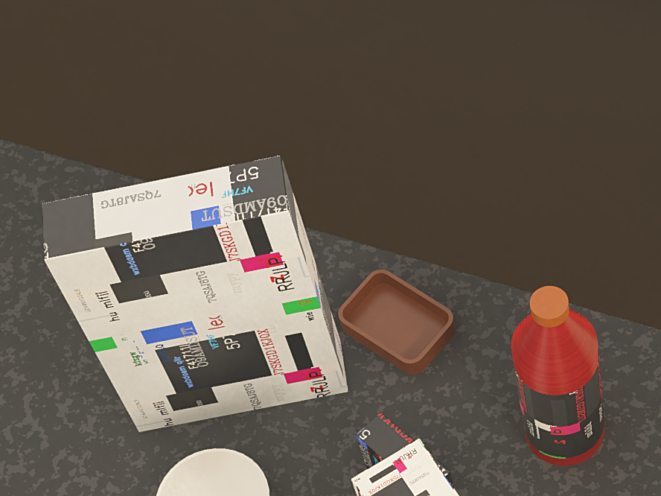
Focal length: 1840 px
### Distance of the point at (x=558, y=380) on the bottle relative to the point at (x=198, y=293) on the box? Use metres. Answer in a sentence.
The point at (x=198, y=293) on the box and the point at (x=558, y=380) on the bottle are 0.3 meters apart.

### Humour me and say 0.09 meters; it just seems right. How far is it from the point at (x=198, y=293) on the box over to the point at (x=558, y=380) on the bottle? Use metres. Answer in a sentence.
A straight line from the point at (x=198, y=293) on the box to the point at (x=558, y=380) on the bottle would be 0.3 meters long.

